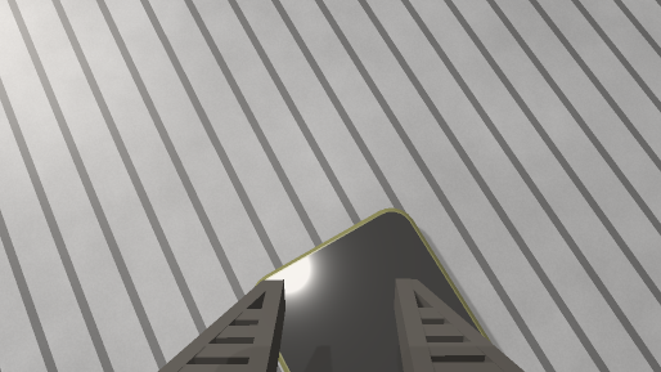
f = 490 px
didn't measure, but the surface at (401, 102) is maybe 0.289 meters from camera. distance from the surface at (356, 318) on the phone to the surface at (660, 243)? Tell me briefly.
~0.129 meters

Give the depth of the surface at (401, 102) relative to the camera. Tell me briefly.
Estimated at 0.216 meters.

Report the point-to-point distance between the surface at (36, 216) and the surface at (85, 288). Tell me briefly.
Just about 0.037 meters.

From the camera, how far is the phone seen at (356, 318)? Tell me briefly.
The phone seen at (356, 318) sits about 0.18 meters away.

